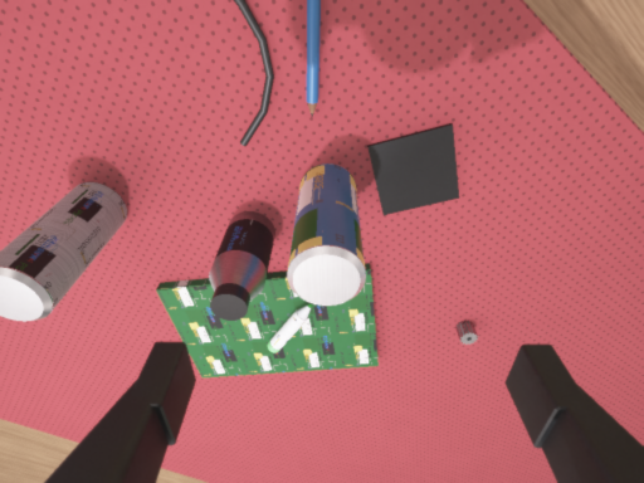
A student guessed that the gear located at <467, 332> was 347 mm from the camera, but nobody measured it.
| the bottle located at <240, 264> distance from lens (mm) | 316 |
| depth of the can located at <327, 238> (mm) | 248 |
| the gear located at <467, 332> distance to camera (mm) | 450 |
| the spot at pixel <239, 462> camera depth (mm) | 691 |
